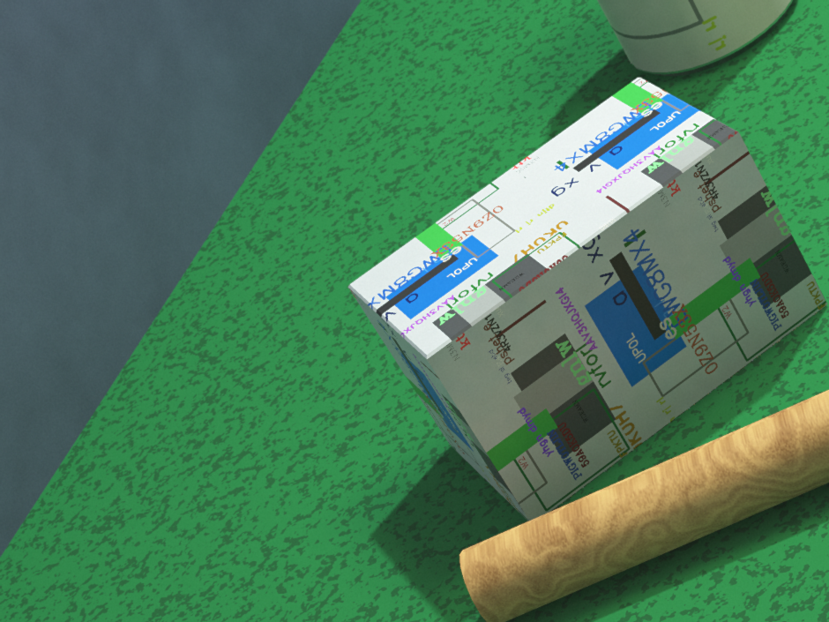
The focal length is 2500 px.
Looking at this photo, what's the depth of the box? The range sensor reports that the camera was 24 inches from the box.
24 inches
